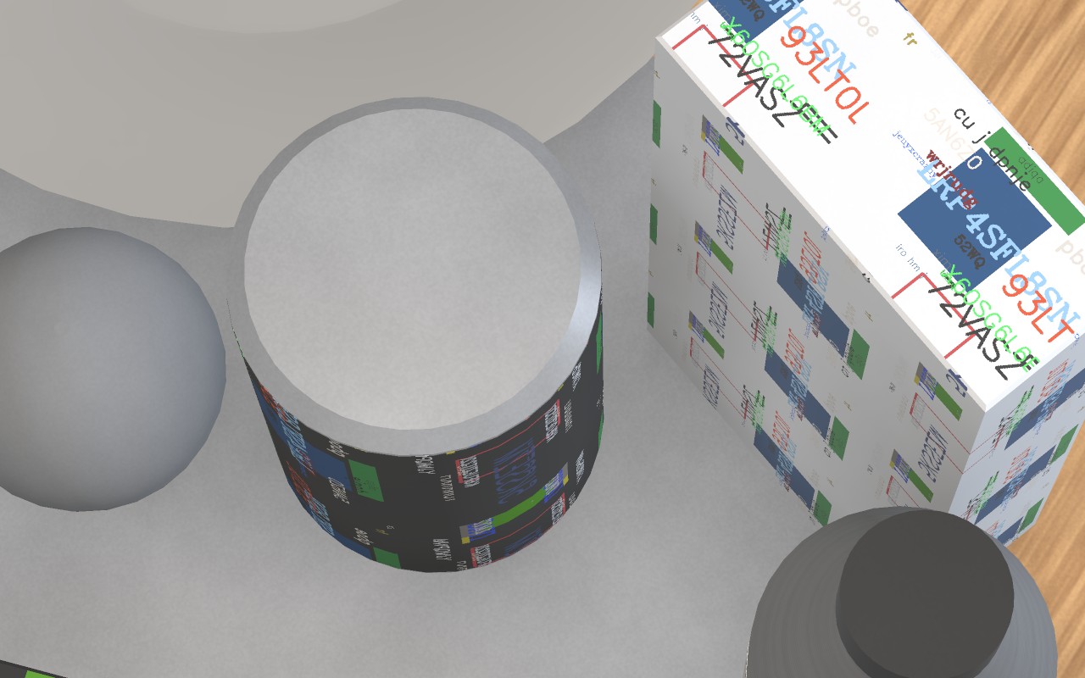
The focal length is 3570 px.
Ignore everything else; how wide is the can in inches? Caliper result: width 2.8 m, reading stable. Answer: 2.8 m can't be right. It looks like about 2.8 inches.
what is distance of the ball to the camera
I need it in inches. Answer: 29.4 inches
